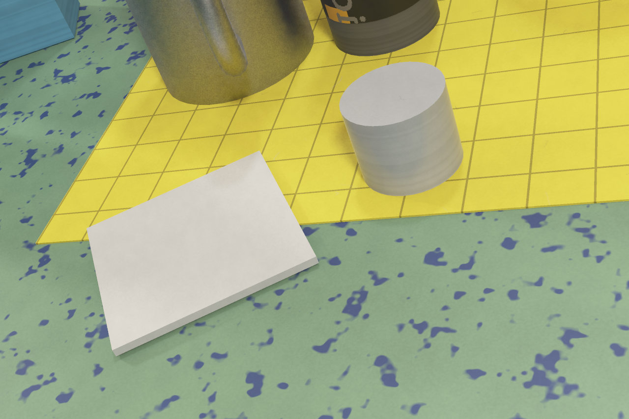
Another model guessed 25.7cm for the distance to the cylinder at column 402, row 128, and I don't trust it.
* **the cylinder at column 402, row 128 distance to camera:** 28.8cm
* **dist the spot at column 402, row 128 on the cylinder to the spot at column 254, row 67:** 10.5cm
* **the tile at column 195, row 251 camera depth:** 31cm
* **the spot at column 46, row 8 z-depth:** 46.4cm
